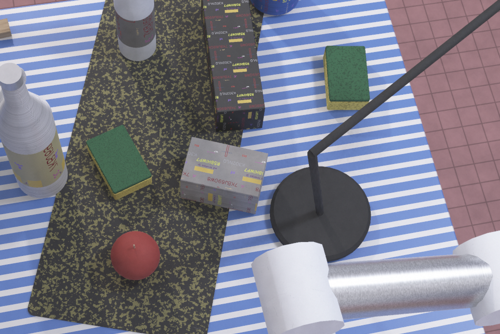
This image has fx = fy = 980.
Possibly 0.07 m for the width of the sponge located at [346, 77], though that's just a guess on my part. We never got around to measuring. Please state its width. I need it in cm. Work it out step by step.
Depth ≈ 156.5 cm
Opposite edges: (325, 79), (367, 76)
Span in the image = sqrt((367 - 325)^2 + (79 - 76)^2) = 42 px
Real span = depth * span in the image / focal length = 156.5 * 42 / 980 = 6.7 cm
